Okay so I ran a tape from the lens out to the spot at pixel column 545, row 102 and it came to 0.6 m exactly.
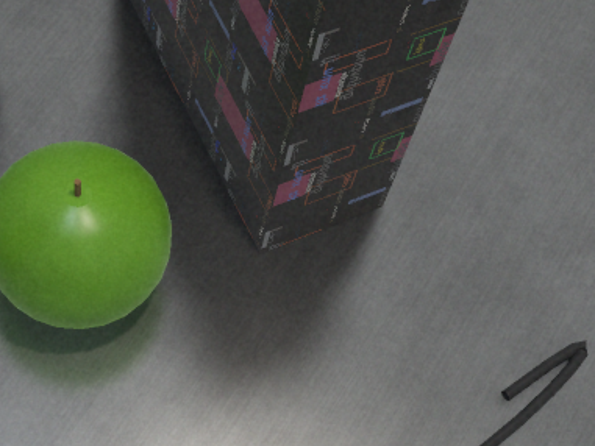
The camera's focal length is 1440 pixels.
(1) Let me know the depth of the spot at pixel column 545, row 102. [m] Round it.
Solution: 0.6
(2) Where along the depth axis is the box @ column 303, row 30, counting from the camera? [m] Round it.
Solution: 0.43
